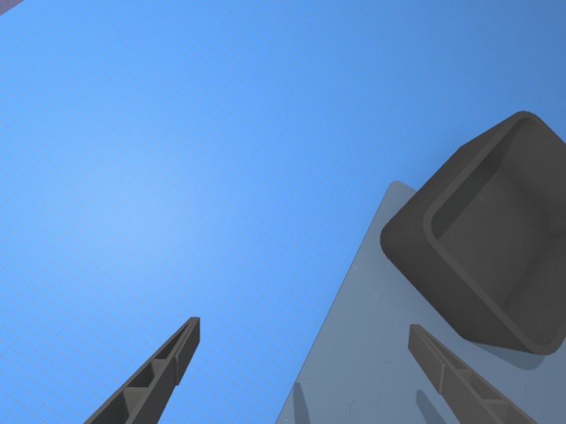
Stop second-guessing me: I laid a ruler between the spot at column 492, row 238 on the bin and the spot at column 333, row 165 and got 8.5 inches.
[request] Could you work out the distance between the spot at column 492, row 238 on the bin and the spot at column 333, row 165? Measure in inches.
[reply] 8.5 inches.
